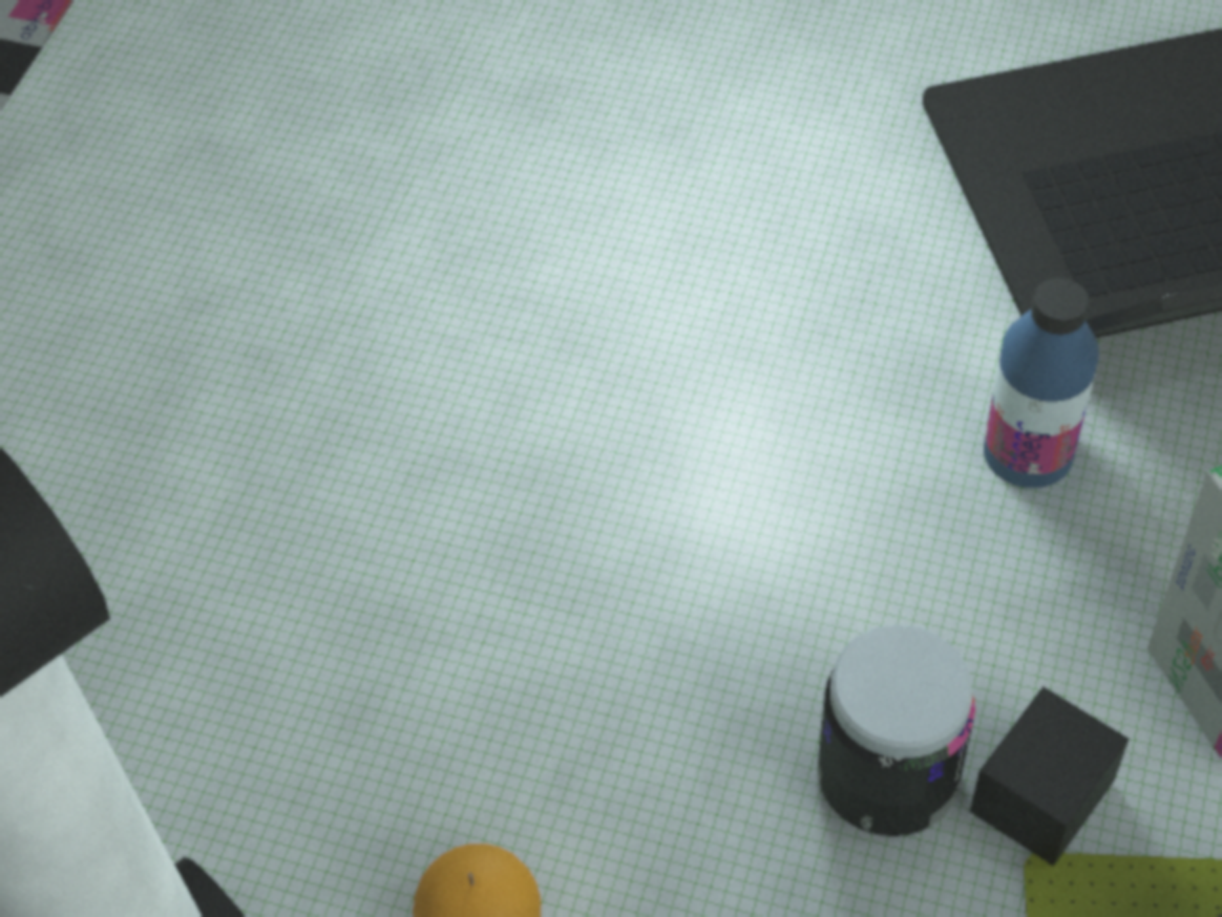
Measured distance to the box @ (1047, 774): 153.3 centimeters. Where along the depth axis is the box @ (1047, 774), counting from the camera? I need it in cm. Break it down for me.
Distance = 153.3 cm (as stated)
Answer: 153.3 cm
